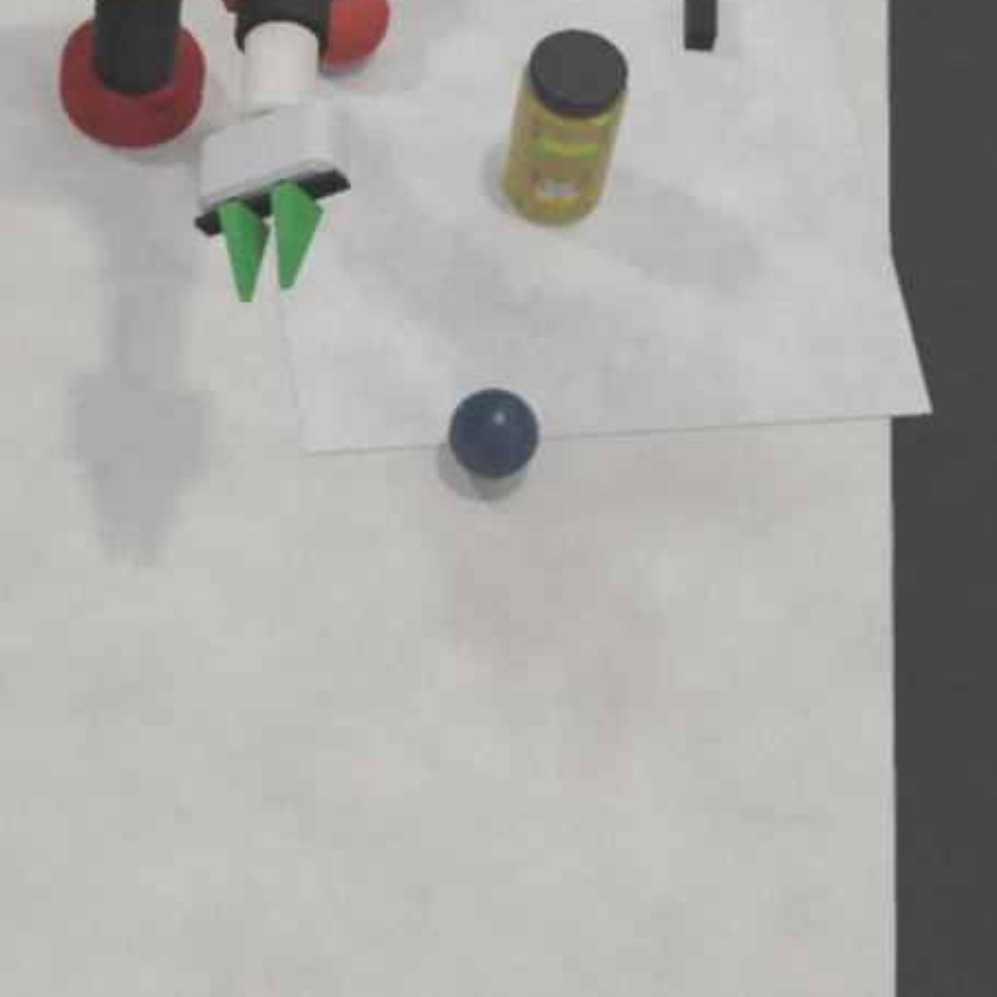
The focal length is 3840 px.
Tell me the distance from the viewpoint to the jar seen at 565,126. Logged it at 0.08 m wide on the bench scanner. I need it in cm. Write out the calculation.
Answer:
Actual span = 8.0 cm (as stated)
Edge pixels: (514, 113), (615, 138)
Span in pixels = sqrt((615 - 514)^2 + (138 - 113)^2) = 104 px
Depth = focal length * actual span / span in pixels = 3840 * 8.0 / 104 = 295.4 cm
